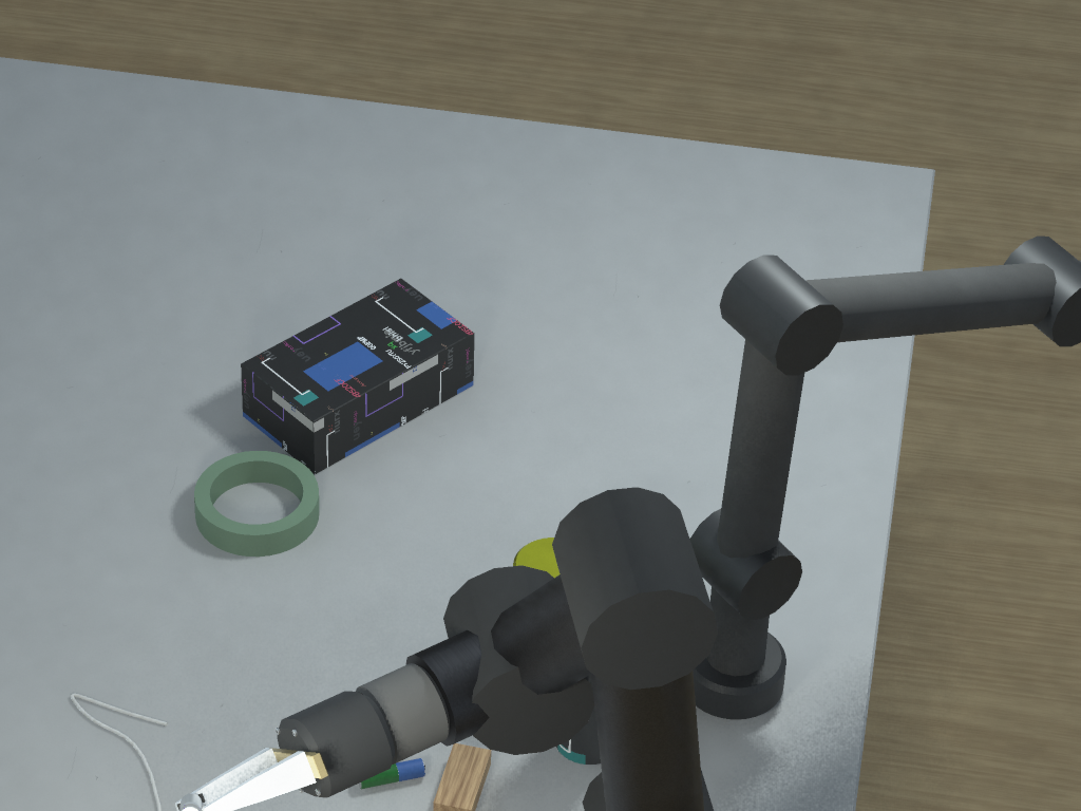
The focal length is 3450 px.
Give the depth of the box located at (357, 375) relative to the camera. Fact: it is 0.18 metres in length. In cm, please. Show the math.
Real size = 18.0 cm (as stated)
Endpoints: (260, 429), (455, 319)
Size in the image = √((455 − 260)² + (429 − 319)²) = 224 px
Depth = focal length × real size / size in the image = 3450 × 18.0 / 224 = 277.2 cm
